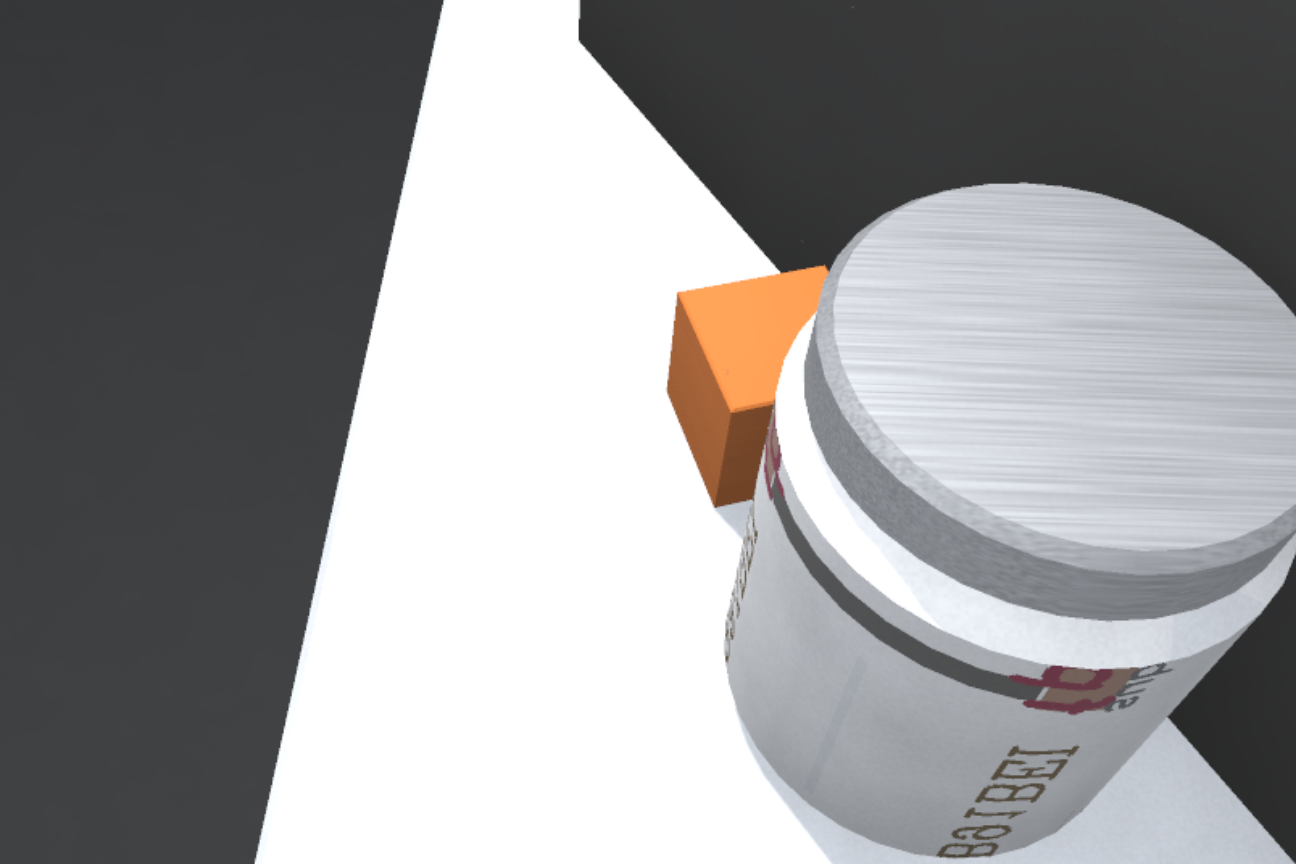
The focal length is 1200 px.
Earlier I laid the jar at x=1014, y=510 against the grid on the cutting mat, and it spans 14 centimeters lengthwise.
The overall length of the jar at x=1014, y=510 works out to 14 centimeters.
